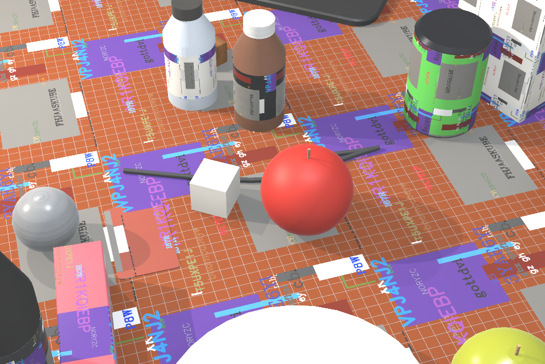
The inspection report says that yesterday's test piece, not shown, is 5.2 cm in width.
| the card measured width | 5.4 cm |
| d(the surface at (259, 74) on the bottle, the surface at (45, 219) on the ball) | 24.6 cm |
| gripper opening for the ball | 5.6 cm |
